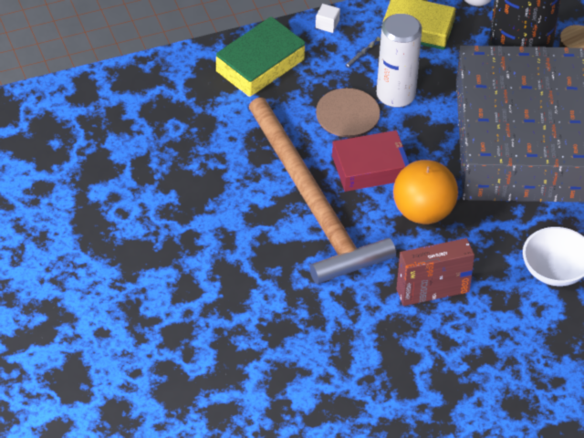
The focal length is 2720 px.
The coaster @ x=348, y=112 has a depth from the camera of 3.66 metres.
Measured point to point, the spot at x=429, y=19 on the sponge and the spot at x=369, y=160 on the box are 0.27 metres apart.
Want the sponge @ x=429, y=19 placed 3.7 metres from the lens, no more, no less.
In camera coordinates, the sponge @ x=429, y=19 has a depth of 3.74 metres.
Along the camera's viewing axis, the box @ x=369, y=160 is 3.57 metres out.
